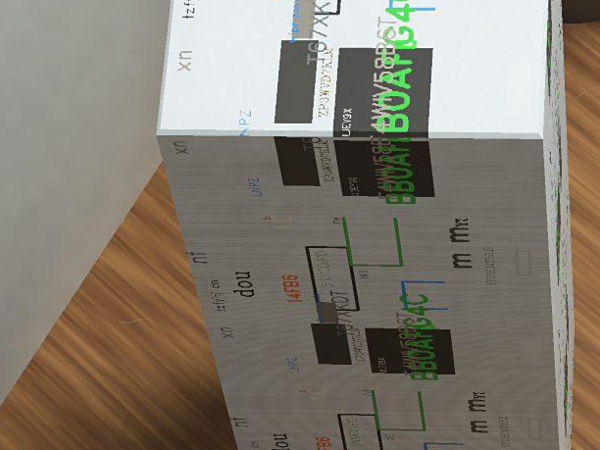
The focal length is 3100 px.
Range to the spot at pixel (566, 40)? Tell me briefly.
Relative to the camera, the spot at pixel (566, 40) sits at a depth of 79.8 cm.
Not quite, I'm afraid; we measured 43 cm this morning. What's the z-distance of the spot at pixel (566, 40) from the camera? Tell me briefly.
Seen from the camera, the spot at pixel (566, 40) lies at a depth of 43 cm.
